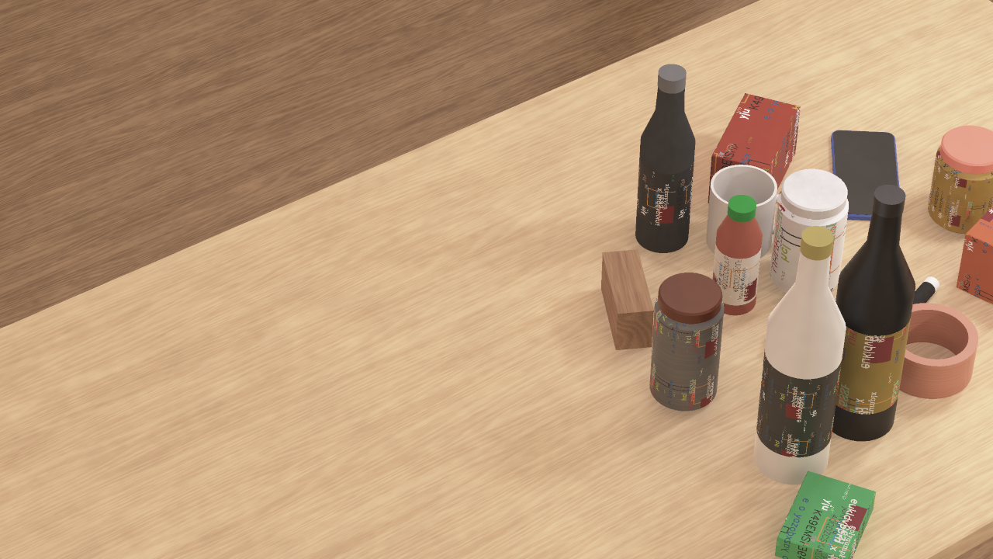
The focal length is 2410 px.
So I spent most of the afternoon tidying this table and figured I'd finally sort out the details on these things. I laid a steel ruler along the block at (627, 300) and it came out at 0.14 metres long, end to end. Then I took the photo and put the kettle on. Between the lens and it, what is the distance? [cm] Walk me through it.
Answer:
True span = 14.0 cm, as given
Edges: (616, 252), (638, 347)
Span in the image = sqrt((638 - 616)^2 + (347 - 252)^2) = 98 px
Depth = focal length * true span / span in the image = 2410 * 14.0 / 98 = 344.3 cm
